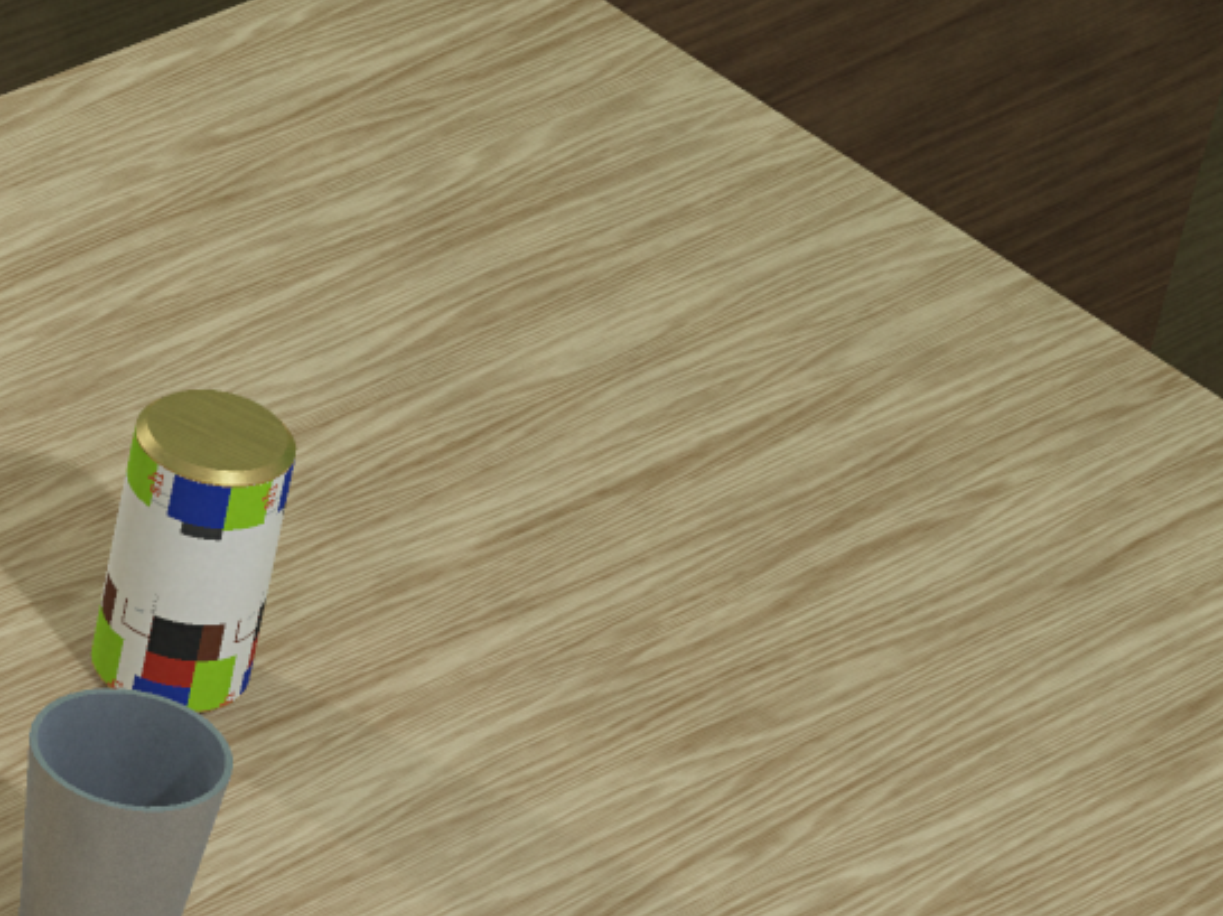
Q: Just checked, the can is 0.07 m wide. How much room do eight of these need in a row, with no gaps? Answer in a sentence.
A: That comes to 0.56 m.
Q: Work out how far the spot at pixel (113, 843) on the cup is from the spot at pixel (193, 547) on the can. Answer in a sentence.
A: The straight-line distance between the spot at pixel (113, 843) on the cup and the spot at pixel (193, 547) on the can is 0.24 m.
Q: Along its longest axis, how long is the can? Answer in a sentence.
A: Along its longest axis, the can measures 0.14 m.
